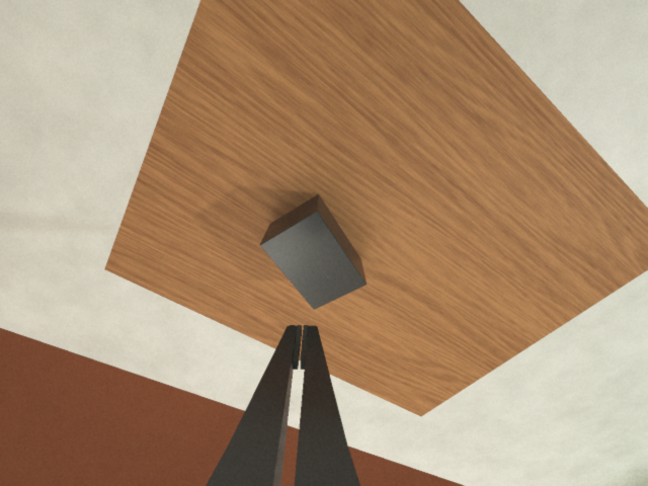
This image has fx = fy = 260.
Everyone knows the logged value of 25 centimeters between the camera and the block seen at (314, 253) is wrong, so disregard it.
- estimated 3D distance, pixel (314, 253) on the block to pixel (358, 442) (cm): 35.1
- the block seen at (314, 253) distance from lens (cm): 18.7
